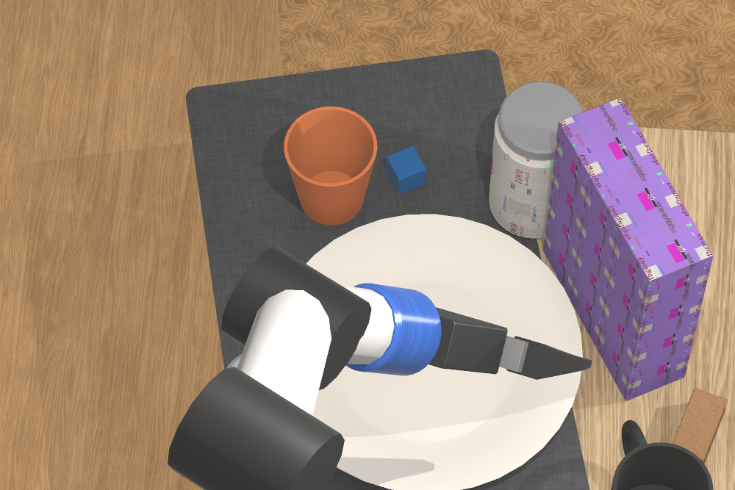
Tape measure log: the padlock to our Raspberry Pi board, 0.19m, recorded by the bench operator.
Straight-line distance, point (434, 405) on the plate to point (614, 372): 0.15m.
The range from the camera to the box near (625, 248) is 2.09m.
